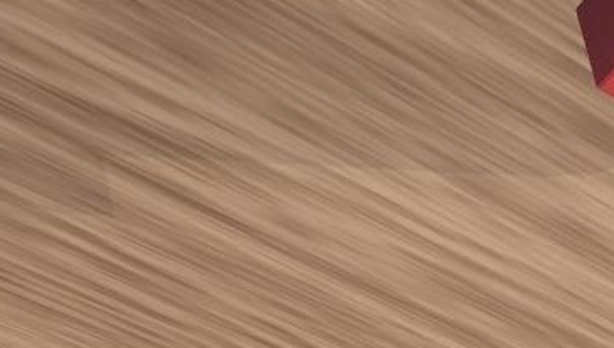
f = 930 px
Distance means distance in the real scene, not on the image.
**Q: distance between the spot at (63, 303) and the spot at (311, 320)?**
0.044 meters

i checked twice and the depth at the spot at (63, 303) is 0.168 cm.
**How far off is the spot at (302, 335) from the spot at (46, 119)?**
0.058 meters

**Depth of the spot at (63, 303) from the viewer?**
It looks closer to 0.168 meters, so I'd double-check that 0.168 cm.

